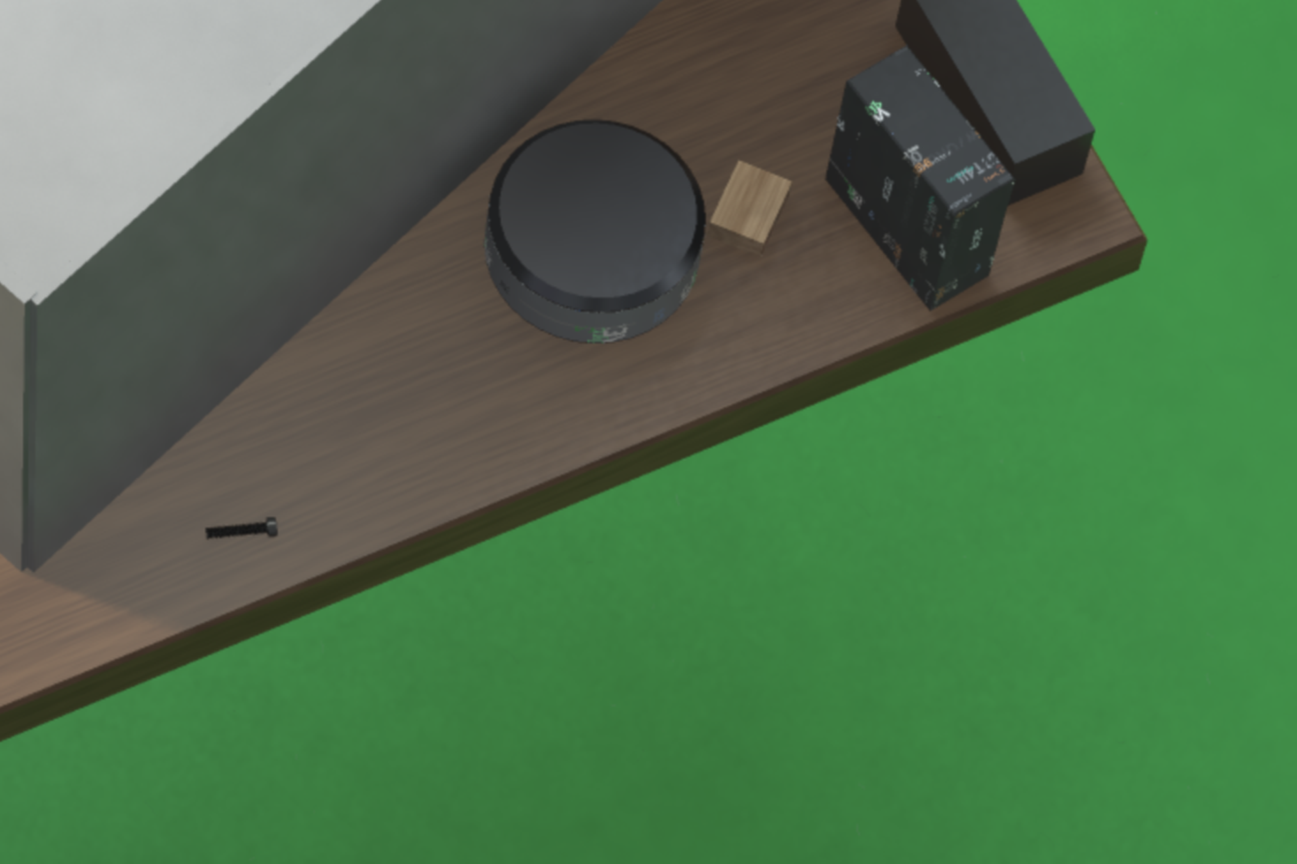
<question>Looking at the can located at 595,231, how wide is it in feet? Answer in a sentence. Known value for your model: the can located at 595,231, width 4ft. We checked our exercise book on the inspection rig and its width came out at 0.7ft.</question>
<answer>I think there's been a mix-up: it looks like 0.3ft, not 4ft.</answer>
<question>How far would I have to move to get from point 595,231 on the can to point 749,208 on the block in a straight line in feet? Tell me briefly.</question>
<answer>approx 0.2ft</answer>
